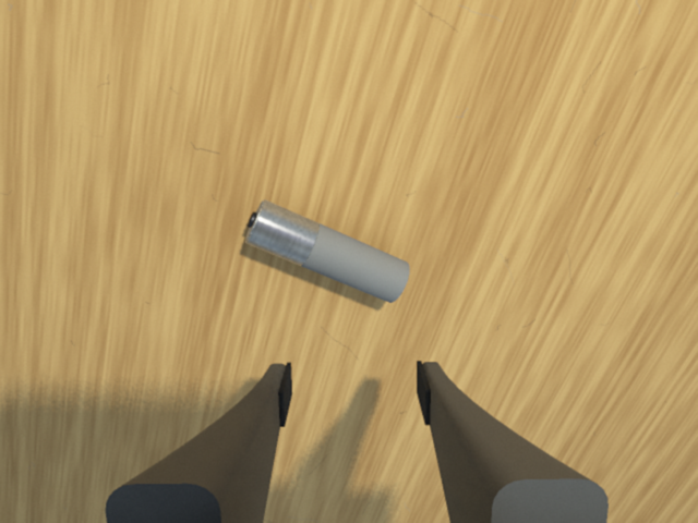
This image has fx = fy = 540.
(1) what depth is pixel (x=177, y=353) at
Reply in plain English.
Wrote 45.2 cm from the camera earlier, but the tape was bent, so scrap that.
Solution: That's 18.6 cm.
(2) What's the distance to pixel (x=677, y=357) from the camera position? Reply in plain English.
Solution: Roughly 20.7 cm.
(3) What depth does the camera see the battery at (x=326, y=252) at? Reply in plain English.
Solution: About 15.9 cm from the camera.
